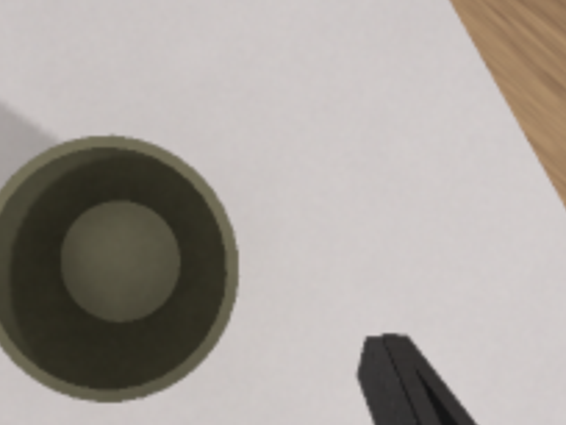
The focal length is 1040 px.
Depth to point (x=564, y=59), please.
About 37 cm.
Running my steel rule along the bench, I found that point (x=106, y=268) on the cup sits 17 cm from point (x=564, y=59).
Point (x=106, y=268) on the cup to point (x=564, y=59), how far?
It comes to 17 cm.
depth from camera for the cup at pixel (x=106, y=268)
Depth: 35 cm.
